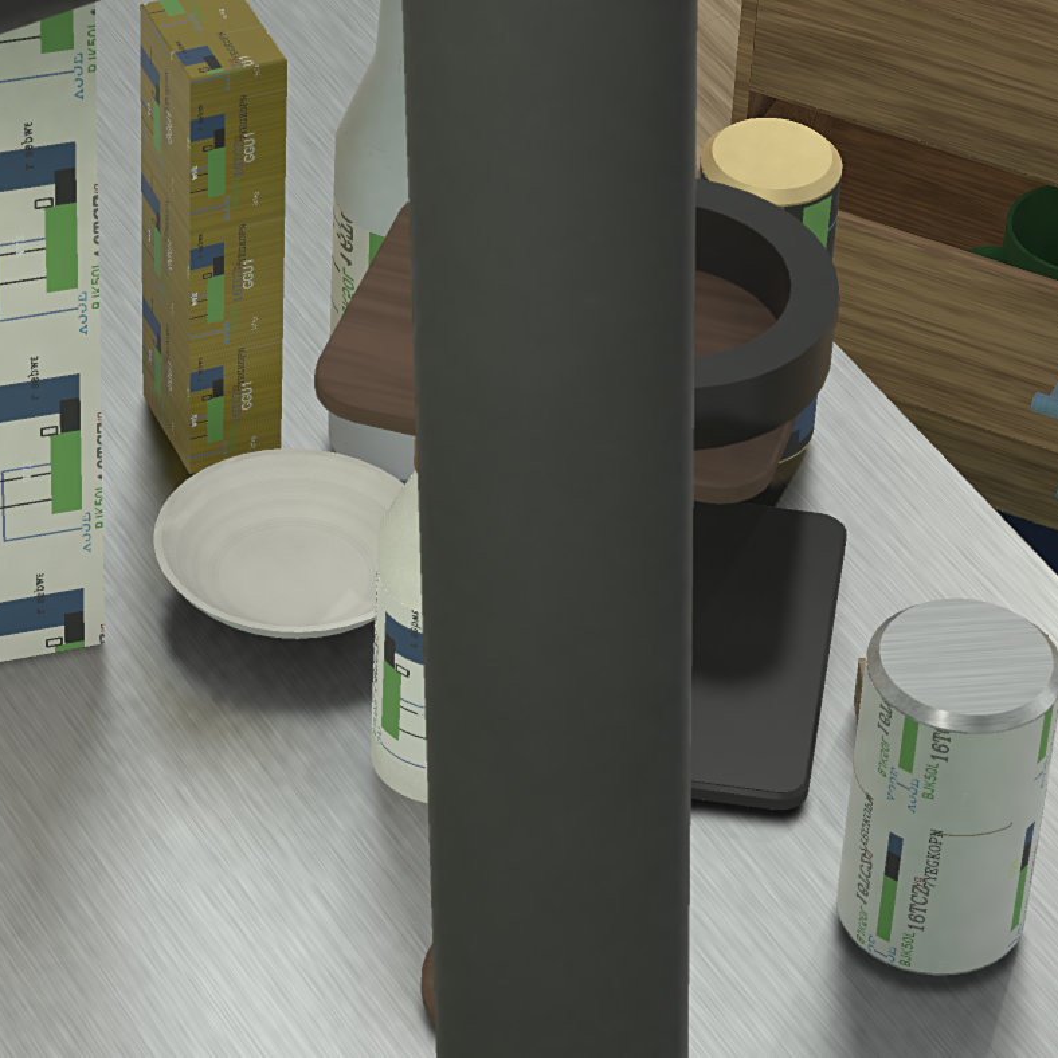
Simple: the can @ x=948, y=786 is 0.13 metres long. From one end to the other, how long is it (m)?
0.13 metres
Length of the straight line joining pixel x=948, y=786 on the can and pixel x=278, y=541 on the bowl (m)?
0.32 metres
